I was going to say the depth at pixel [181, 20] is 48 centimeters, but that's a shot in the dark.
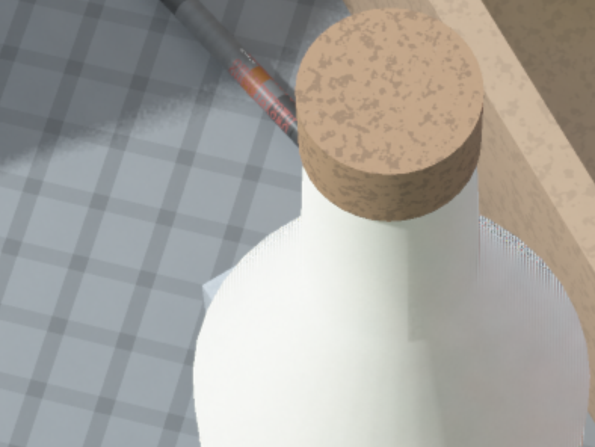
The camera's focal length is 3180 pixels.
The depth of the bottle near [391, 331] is 55 centimeters.
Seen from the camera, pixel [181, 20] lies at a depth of 85 centimeters.
